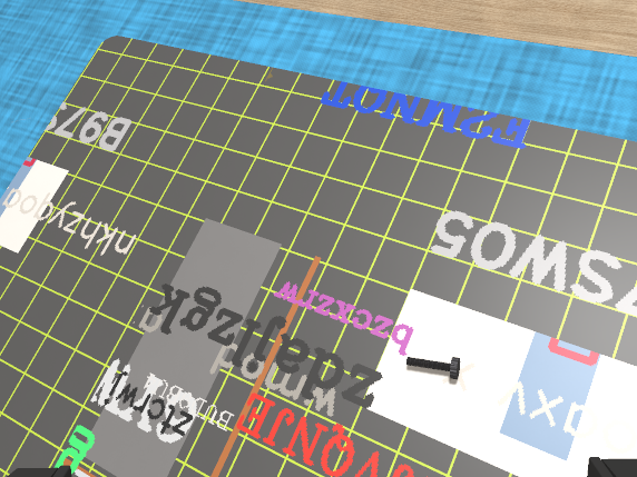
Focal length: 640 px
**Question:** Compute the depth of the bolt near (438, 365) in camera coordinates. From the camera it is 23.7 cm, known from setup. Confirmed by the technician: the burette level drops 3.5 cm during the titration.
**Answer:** 23.7 cm

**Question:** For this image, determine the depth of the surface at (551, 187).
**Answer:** 25.6 cm

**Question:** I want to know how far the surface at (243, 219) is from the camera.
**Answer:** 29.6 cm

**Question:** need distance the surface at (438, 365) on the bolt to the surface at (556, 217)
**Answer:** 7.5 cm

